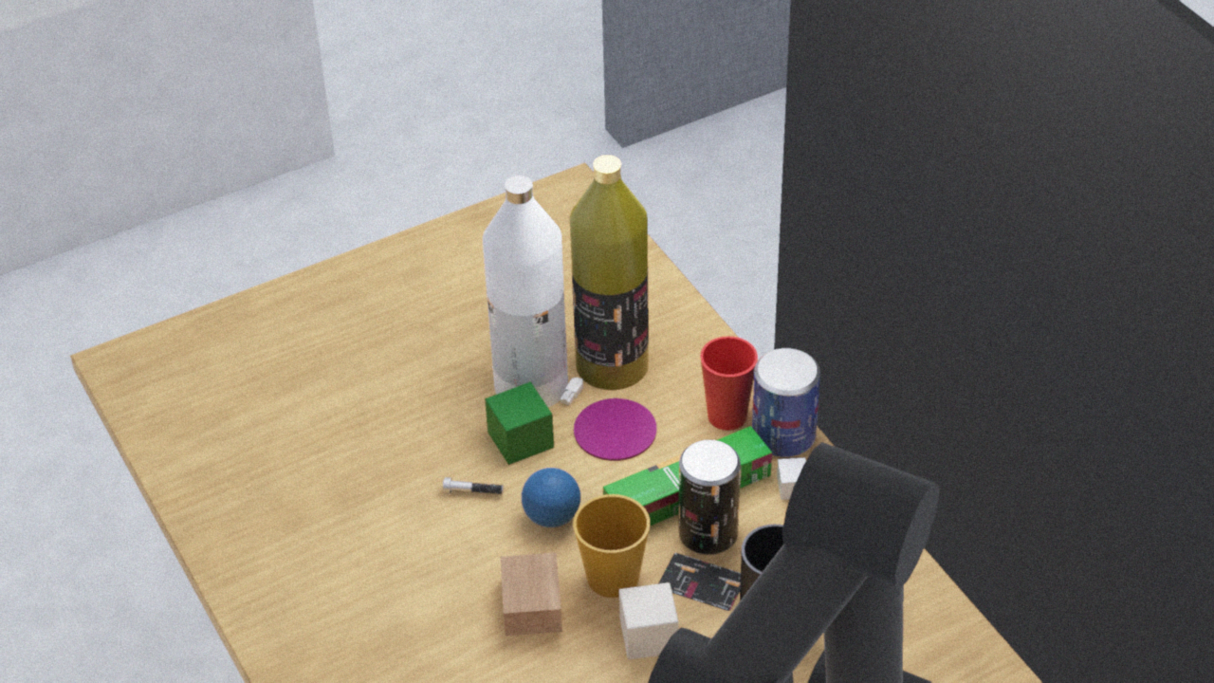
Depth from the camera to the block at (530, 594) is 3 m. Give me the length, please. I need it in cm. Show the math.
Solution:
Depth = 300.0 cm, as given
Endpoints: (528, 555), (533, 633)
Size in pixels = √((533 − 528)² + (633 − 555)²) = 78 px
Focal length ≈ 2150 px
Actual size = depth × size in pixels / focal length = 300.0 × 78 / 2150 = 10.9 cm
